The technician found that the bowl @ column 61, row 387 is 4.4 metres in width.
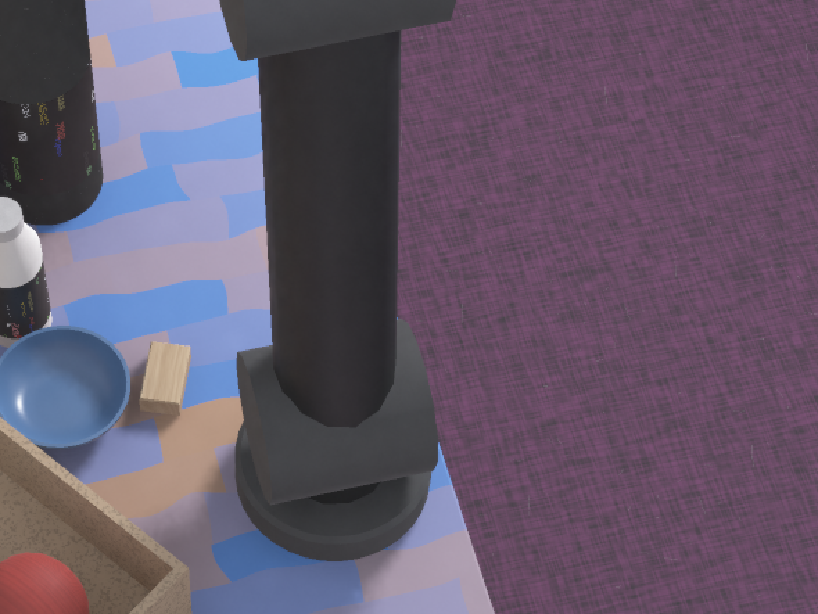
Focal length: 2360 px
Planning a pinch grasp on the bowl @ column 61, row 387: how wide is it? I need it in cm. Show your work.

4.4 metres can't be right, so I'll go by the picture.
Depth ≈ 172.0 cm
Edges: (13, 345), (113, 425)
Span in the image = sqrt((113 - 13)^2 + (425 - 345)^2) = 128 px
Real span = depth * span in the image / focal length = 172.0 * 128 / 2360 = 9.3 cm
